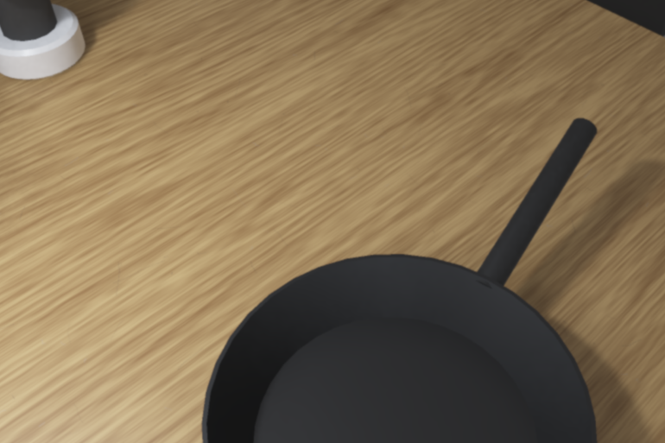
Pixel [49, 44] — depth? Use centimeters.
73
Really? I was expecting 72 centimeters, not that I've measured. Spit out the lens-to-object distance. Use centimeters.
73
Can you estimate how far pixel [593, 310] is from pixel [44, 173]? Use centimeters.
47.7
